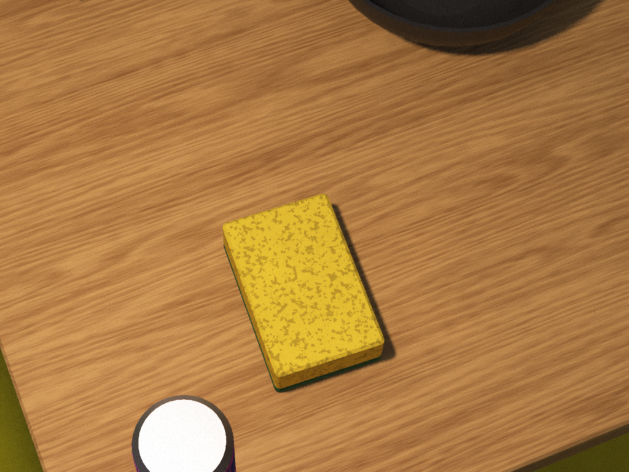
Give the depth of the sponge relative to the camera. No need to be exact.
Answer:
about 91 centimetres
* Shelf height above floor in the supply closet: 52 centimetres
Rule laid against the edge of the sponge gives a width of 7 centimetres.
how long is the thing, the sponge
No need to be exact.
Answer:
about 11 centimetres
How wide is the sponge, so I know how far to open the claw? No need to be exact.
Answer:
7 centimetres
